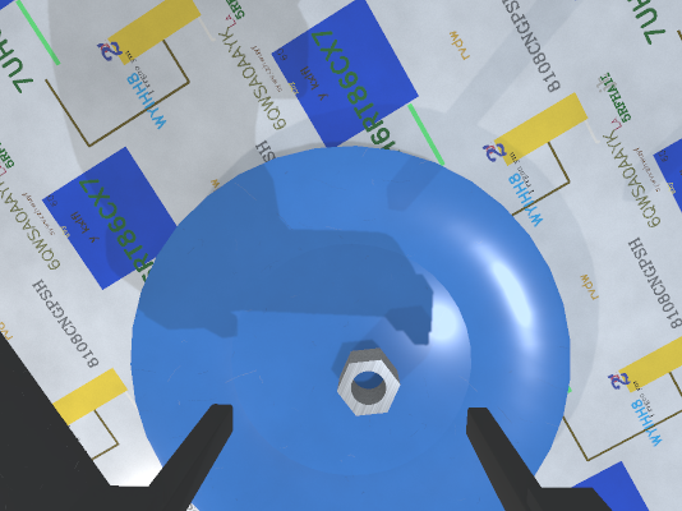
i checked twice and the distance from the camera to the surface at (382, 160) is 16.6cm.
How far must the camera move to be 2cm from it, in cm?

14.6cm

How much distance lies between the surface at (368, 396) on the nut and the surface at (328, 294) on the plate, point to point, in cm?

About 6.7cm

